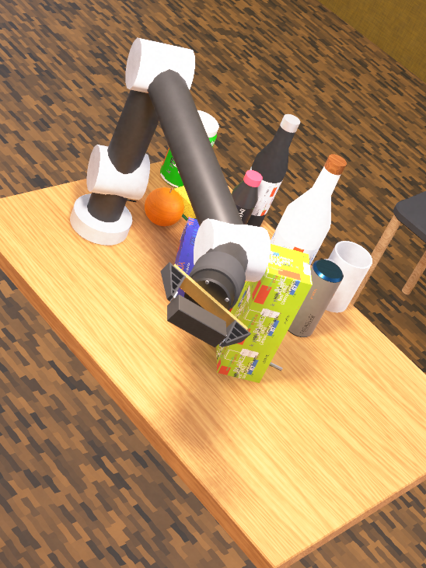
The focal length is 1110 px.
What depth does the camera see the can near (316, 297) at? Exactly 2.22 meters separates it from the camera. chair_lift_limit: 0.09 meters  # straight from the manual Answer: No need to estimate: it's 2.22 meters.
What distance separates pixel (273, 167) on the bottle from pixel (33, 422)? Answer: 1.27 meters
